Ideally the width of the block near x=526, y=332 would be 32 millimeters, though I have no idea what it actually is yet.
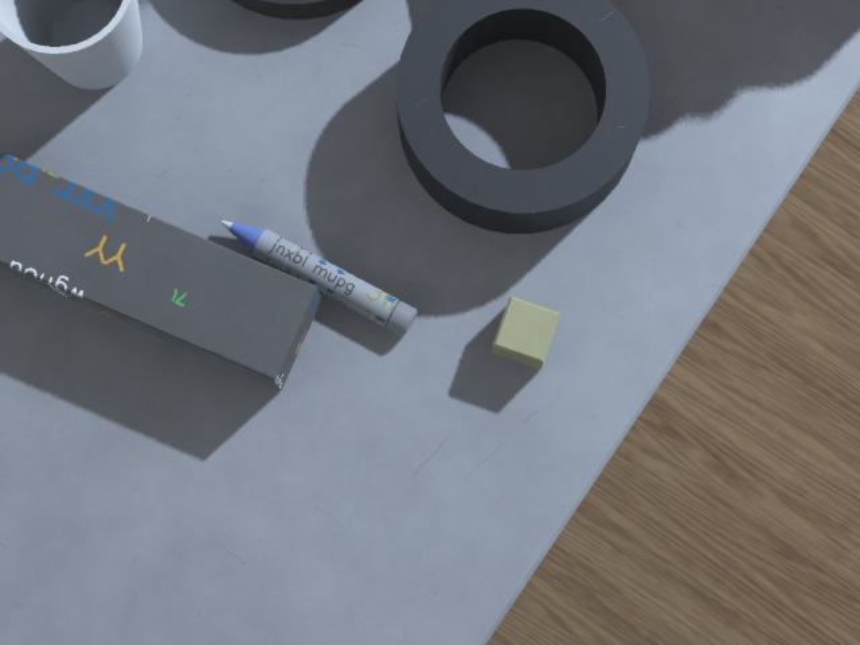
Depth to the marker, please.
Approximately 909 millimeters.
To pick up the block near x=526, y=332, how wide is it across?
Approximately 25 millimeters.
